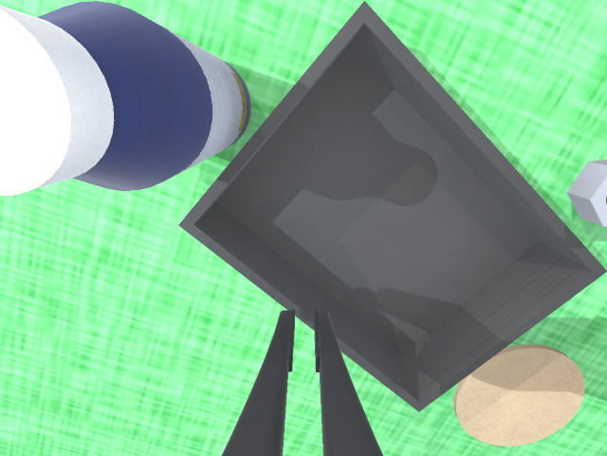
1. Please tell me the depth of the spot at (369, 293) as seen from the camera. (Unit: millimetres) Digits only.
212
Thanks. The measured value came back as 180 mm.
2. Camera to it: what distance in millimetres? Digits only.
180
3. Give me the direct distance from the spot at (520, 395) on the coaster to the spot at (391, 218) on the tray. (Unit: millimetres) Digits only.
137
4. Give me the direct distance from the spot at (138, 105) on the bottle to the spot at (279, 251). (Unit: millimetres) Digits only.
116
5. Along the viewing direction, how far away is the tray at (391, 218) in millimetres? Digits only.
166
